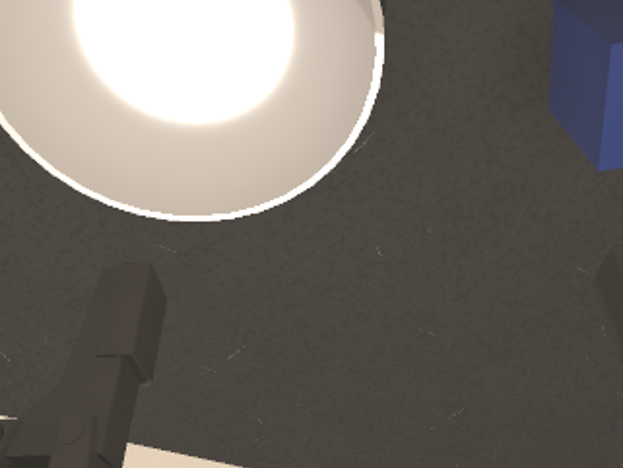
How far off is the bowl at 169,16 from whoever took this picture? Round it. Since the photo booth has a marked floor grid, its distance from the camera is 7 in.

7 in

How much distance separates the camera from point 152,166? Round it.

approx. 8 in

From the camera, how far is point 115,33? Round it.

approx. 7 in

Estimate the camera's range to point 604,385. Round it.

approx. 12 in

